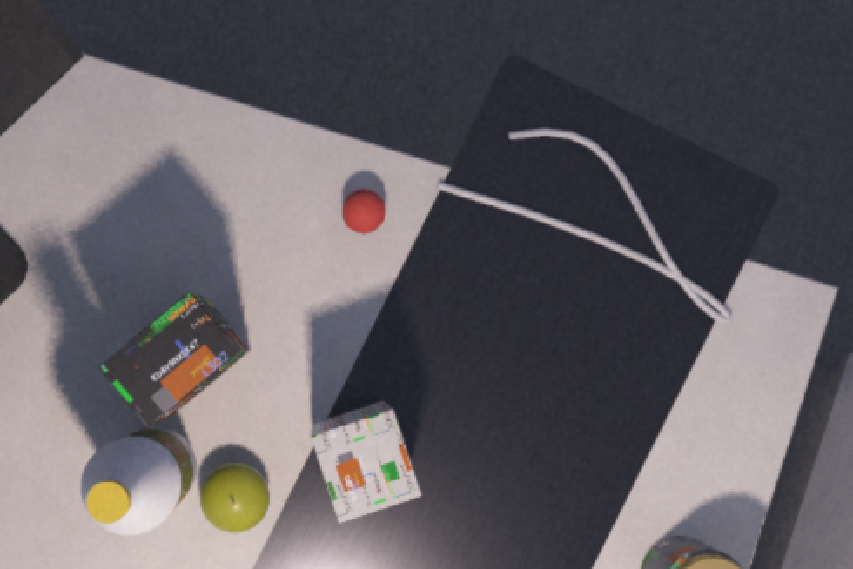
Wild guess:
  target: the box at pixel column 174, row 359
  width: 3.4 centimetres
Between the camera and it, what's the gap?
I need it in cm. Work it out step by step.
Physical size: about 6.4 cm
Edges: (148, 327), (200, 390)
Size in pixels = sqrt((200 - 148)^2 + (390 - 327)^2) = 82 px
Focal length: about 1450 px
Distance from the camera = focal length * physical size / size in pixels = 1450 * 6.4 / 82 = 113.2 cm
